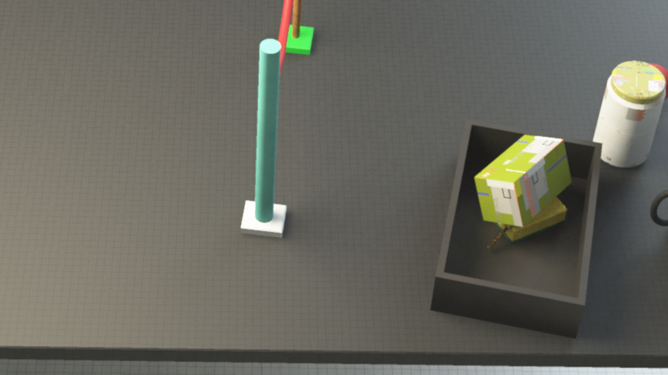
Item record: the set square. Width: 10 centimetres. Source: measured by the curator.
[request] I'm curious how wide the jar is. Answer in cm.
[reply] 8 centimetres
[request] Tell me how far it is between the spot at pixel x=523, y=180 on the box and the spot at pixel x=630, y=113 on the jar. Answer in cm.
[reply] 21 centimetres
